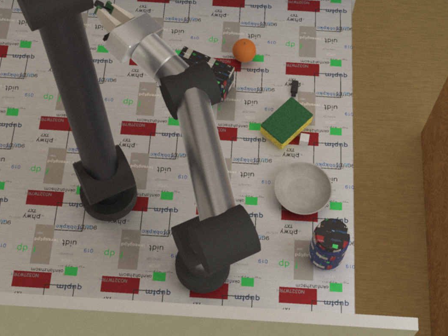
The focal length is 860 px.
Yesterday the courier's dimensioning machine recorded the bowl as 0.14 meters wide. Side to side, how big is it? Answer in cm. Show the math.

Physical size ≈ 14.0 cm, as given
There's nothing to calculate: the width is 14.0 cm.
